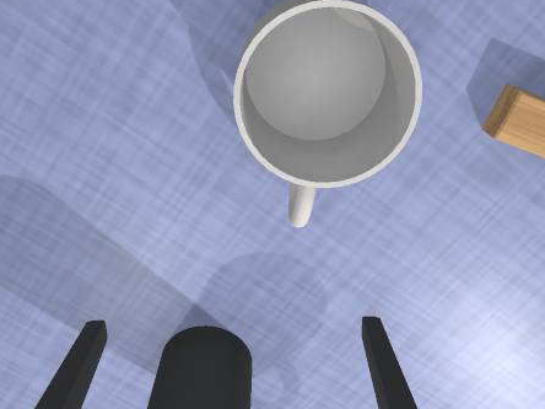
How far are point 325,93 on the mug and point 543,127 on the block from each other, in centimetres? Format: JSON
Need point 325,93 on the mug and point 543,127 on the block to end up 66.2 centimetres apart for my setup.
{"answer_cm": 12.9}

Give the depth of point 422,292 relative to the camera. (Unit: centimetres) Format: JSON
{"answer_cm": 38.7}

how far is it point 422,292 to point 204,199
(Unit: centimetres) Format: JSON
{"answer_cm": 17.1}

